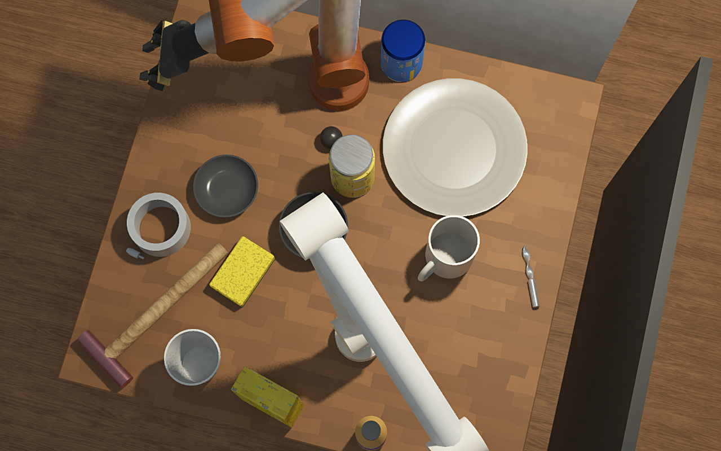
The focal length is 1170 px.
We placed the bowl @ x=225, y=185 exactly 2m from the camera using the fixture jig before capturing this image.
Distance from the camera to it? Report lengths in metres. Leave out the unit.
2
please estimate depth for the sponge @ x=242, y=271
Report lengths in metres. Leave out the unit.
1.94
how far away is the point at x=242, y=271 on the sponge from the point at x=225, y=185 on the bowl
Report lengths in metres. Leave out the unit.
0.16
